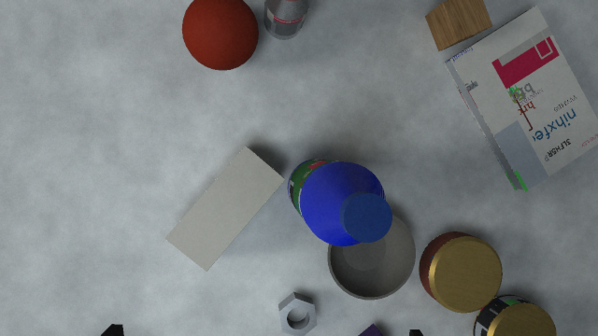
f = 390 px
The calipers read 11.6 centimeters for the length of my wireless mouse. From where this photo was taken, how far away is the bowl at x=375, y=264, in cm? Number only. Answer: 44.7
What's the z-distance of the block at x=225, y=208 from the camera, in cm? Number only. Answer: 38.3
